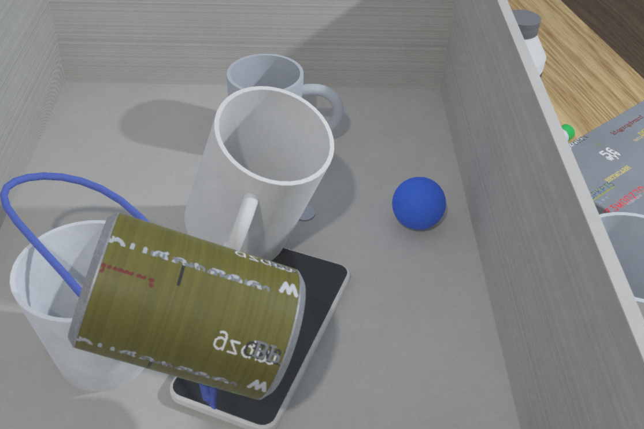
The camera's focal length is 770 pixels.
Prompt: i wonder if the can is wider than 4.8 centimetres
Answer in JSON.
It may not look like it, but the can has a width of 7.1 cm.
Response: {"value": true}

